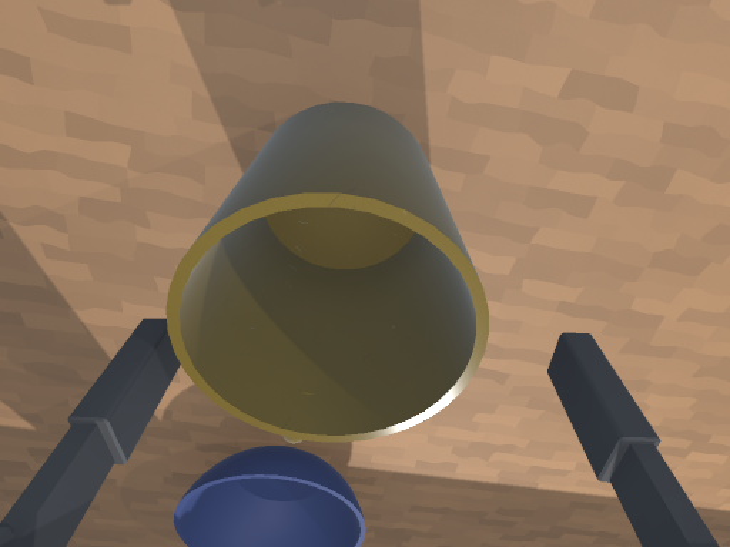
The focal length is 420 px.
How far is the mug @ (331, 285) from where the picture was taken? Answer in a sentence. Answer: Relative to the camera, the mug @ (331, 285) sits at a depth of 18.5cm.
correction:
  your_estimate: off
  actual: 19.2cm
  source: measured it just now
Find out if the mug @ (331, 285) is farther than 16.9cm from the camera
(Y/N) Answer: Y.
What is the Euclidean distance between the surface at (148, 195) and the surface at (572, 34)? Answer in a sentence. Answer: The straight-line distance between the surface at (148, 195) and the surface at (572, 34) is 18.5cm.
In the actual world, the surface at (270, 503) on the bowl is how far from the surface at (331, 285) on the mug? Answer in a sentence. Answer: A string stretched from the surface at (270, 503) on the bowl to the surface at (331, 285) on the mug would measure 21.1cm.
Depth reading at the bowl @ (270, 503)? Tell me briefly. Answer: The distance from the camera to the bowl @ (270, 503) is 31.1cm.
